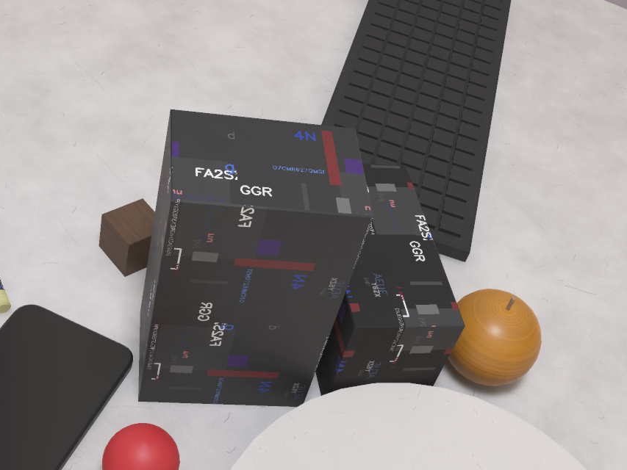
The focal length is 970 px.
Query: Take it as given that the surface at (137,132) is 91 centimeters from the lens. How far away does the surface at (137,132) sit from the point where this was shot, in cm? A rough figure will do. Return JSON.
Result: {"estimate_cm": 91}
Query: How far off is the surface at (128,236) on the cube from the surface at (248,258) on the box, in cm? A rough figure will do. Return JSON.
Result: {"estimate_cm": 19}
